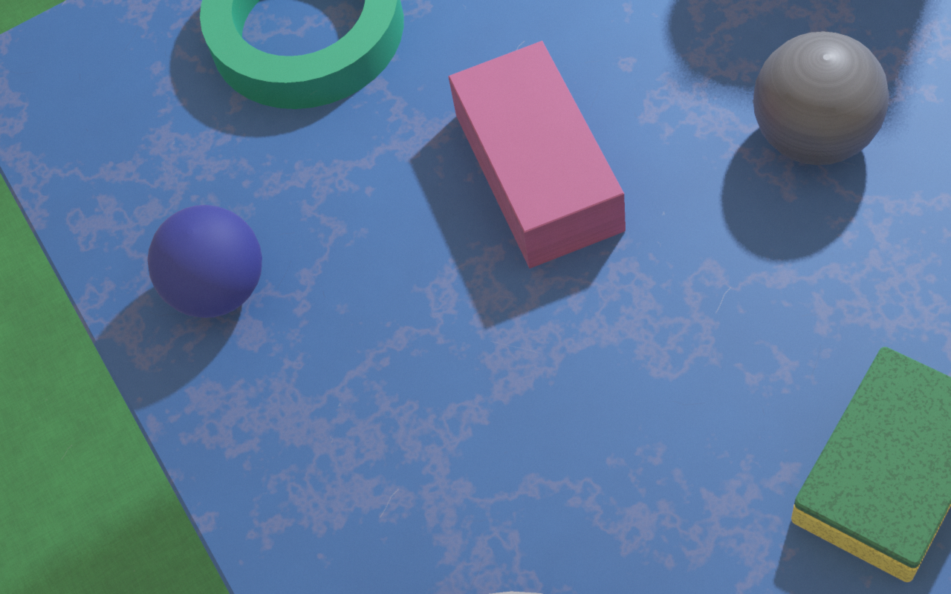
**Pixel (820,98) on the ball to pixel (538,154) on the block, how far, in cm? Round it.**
I get 14 cm.

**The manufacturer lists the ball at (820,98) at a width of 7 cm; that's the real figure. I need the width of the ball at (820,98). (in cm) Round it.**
7 cm wide.

